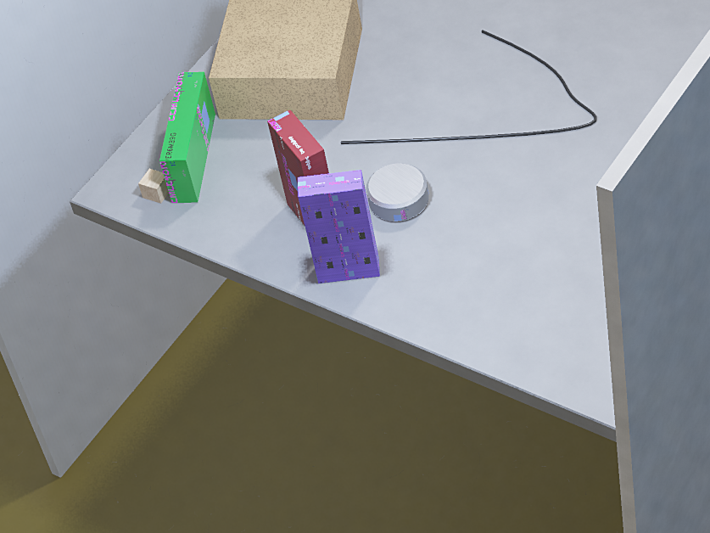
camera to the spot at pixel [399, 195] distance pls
9.7 ft
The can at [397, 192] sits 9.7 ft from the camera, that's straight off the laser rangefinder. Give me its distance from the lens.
9.7 ft
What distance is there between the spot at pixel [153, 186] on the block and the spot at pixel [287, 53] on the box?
0.9 ft
